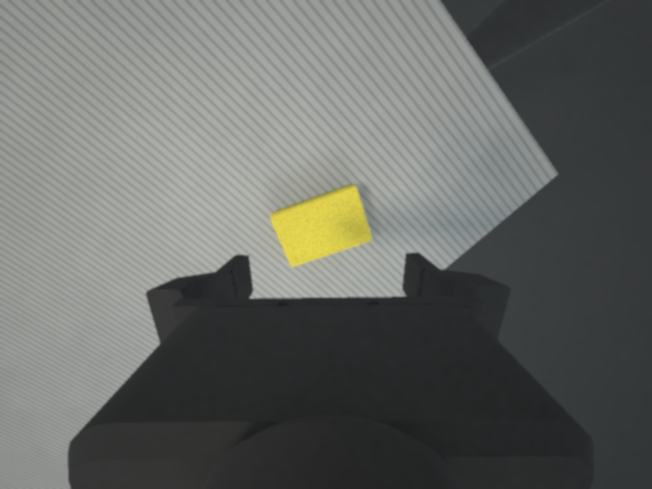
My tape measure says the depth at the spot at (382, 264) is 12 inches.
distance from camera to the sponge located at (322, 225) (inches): 10
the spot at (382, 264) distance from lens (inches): 12
